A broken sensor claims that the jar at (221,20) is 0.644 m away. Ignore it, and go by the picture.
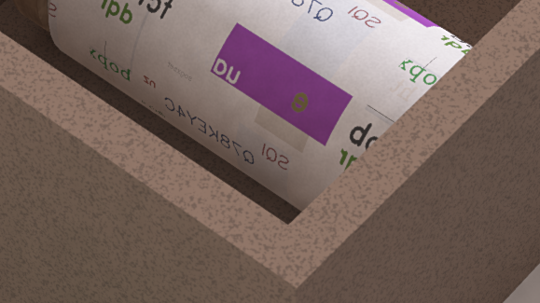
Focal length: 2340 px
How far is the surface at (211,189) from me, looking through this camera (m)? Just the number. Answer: 0.551
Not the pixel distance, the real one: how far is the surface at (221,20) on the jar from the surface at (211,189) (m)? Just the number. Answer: 0.119
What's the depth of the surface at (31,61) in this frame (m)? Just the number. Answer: 0.573
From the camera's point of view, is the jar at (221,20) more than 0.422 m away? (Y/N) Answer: Y.
